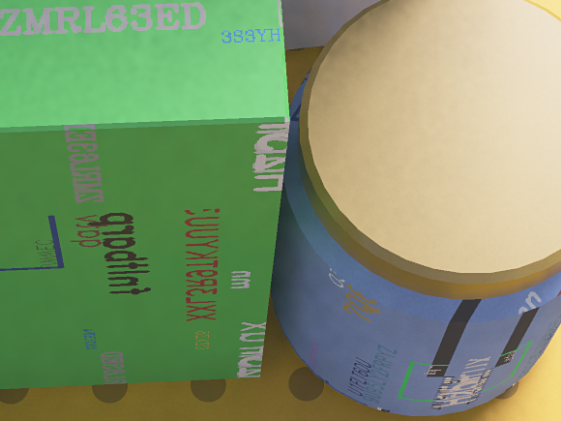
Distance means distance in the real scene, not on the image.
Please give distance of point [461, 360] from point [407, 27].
I get 89 millimeters.

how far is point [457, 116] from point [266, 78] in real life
Approximately 87 millimeters.

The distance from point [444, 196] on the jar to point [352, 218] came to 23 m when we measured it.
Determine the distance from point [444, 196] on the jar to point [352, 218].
I think there's been a mix-up: it looks like 23 millimeters, not 23 m.

